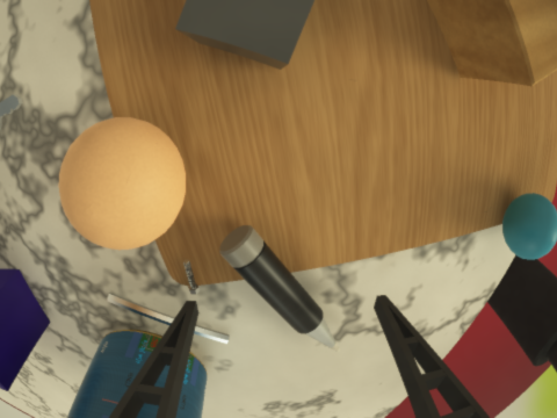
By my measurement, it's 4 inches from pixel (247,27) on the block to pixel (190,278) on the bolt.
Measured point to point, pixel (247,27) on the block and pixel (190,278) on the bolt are 4 inches apart.
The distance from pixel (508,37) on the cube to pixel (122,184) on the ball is 4.6 inches.
